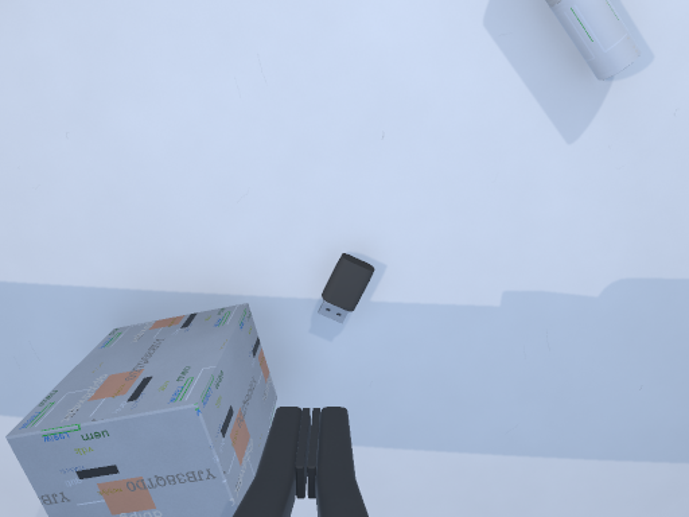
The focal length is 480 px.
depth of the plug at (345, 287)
24.3 cm
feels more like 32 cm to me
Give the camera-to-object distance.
24.3 cm
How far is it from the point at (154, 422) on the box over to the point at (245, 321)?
7.8 cm
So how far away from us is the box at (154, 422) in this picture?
17.8 cm
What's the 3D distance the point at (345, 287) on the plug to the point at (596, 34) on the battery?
15.4 cm
